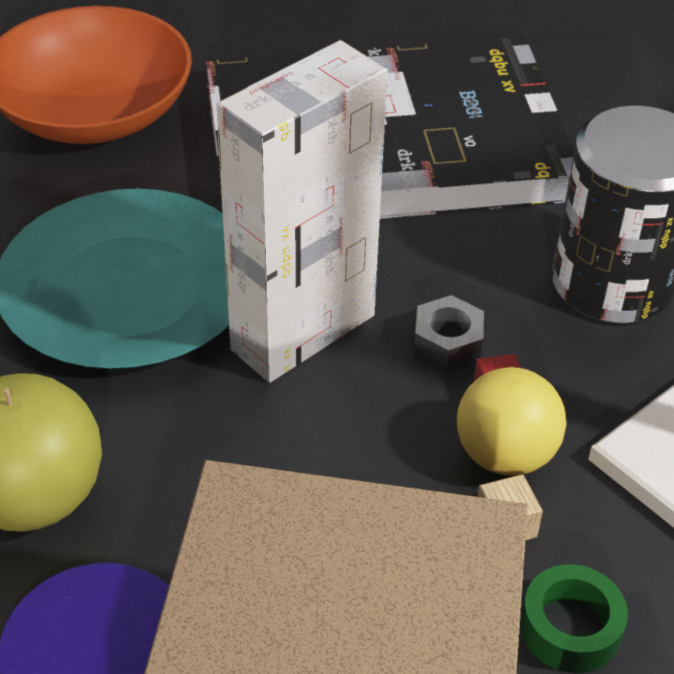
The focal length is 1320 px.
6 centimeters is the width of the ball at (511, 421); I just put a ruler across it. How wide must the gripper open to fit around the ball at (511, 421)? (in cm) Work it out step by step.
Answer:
Real size = 6.0 cm (given)
So the width is 6.0 cm.
